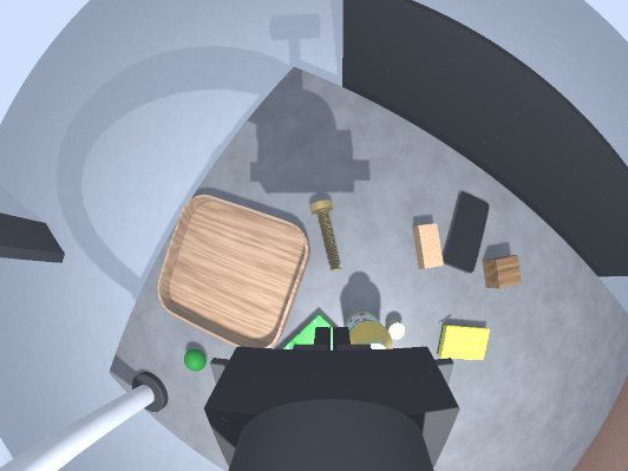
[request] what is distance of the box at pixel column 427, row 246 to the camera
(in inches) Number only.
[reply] 16.3
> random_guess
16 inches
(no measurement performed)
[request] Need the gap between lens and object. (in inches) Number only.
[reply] 16.3
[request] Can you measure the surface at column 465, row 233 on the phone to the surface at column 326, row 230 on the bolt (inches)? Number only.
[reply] 9.9
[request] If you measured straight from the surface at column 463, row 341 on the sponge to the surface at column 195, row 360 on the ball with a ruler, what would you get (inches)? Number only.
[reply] 18.4
